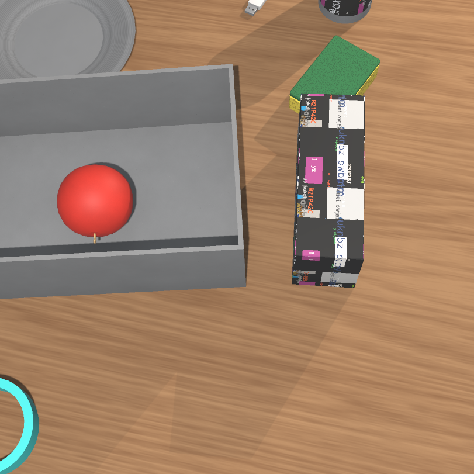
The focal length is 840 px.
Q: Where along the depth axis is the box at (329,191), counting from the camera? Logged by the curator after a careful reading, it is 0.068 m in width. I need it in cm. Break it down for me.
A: True span = 6.8 cm, as given
Edges: (295, 189), (363, 191)
Apparent span = √((363 - 295)² + (191 - 189)²) = 68 px
Distance = focal length × true span / apparent span = 840 × 6.8 / 68 = 84.0 cm
